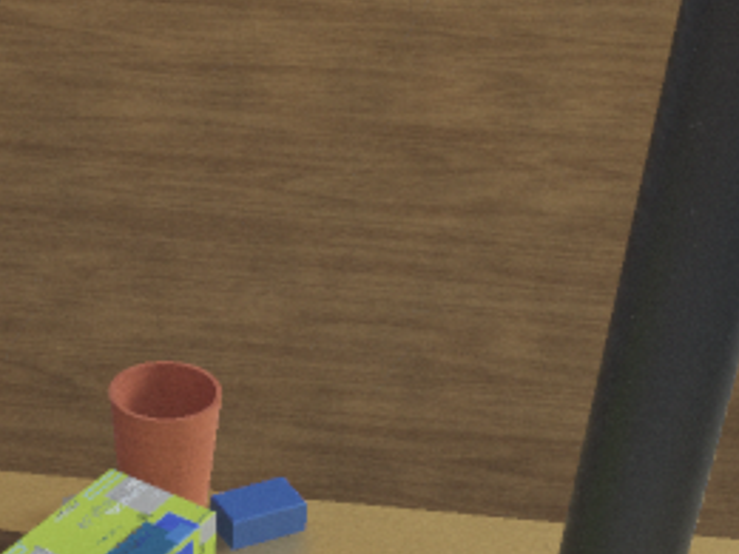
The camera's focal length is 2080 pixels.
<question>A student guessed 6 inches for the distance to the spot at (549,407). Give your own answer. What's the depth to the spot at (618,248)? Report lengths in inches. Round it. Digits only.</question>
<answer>62</answer>
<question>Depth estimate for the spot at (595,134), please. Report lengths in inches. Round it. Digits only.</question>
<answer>60</answer>
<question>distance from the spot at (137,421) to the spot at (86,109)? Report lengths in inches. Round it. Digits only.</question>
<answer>17</answer>
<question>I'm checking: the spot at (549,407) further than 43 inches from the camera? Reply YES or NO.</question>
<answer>YES</answer>
